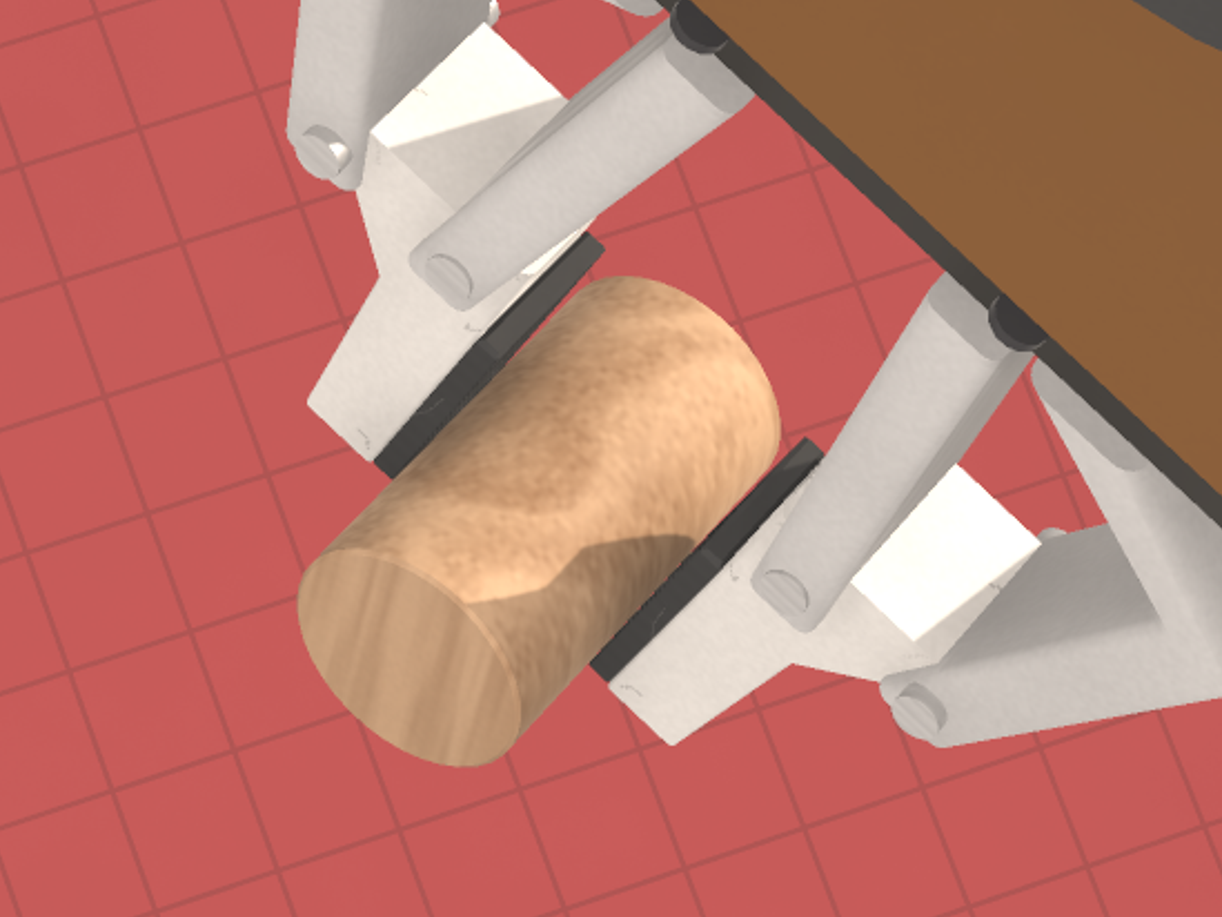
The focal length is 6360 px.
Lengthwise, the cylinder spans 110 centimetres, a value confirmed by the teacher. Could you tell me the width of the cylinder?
2.3 centimetres

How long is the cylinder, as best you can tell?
That 110 centimetres doesn't fit this picture. I'd estimate 4.9 centimetres.

